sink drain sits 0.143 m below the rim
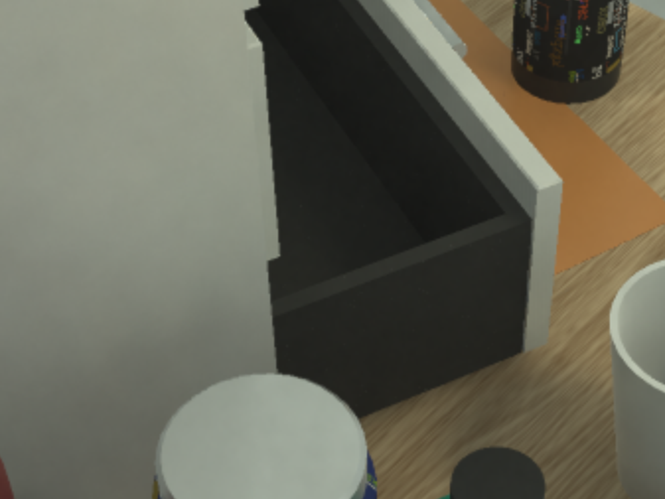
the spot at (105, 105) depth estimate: 0.524 m
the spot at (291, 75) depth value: 0.881 m
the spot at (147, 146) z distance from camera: 0.543 m
